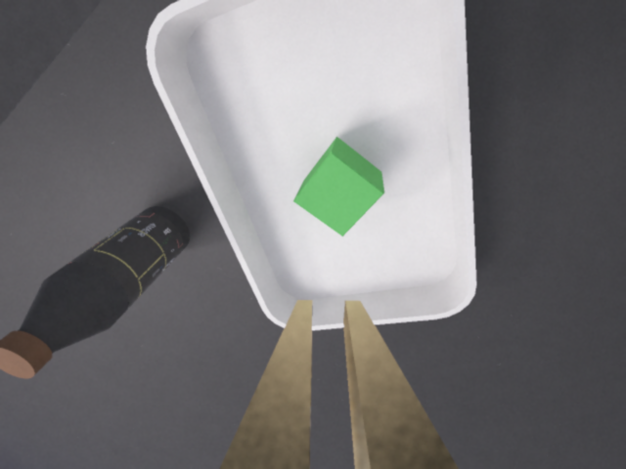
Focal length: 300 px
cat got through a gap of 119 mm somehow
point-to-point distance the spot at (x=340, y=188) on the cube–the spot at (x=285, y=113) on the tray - 84 mm
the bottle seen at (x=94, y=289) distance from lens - 223 mm
